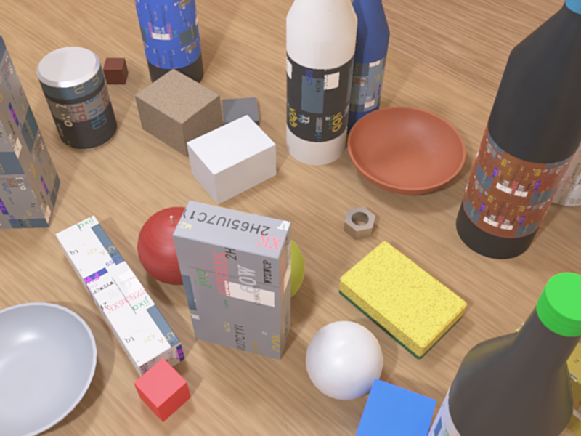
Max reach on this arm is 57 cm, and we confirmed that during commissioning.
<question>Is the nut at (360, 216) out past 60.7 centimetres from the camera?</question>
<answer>Yes.</answer>
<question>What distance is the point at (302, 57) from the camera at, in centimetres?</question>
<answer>69.9 centimetres.</answer>
